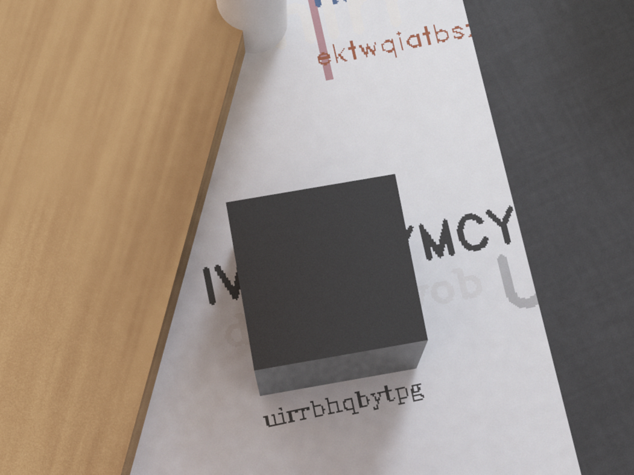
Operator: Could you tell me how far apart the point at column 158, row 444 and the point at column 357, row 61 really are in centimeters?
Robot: 10.3
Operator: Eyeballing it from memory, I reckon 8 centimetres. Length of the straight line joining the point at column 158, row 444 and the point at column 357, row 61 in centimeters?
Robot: 10.3
